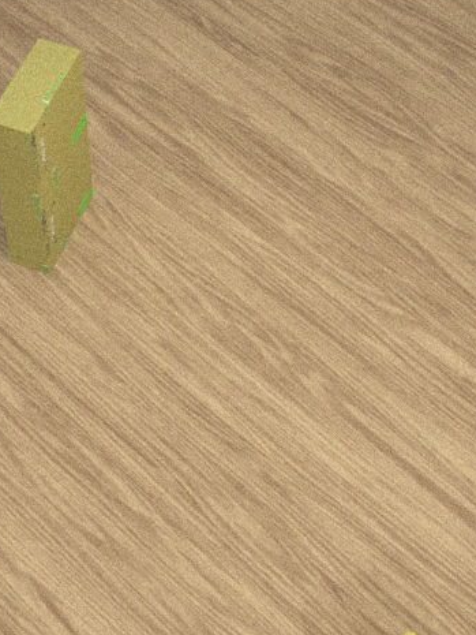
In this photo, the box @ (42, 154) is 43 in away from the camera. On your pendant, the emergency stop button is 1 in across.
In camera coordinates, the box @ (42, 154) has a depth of 43 in.
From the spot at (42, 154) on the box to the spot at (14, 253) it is 6 in.
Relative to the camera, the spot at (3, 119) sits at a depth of 41 in.
